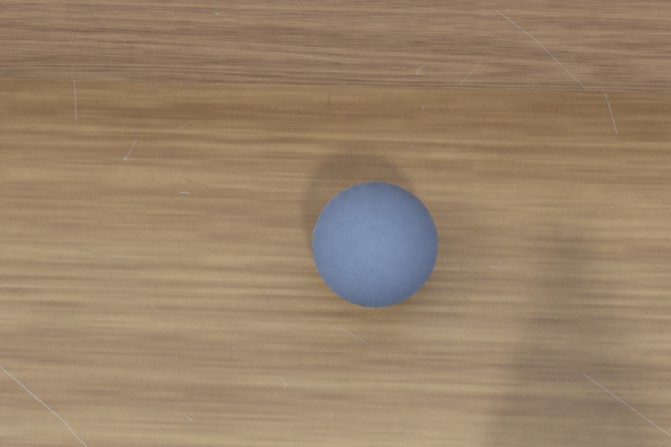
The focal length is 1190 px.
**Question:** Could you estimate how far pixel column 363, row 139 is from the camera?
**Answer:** around 27.4 inches

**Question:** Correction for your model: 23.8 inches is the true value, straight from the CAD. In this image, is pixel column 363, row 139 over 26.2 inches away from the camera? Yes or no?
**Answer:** no

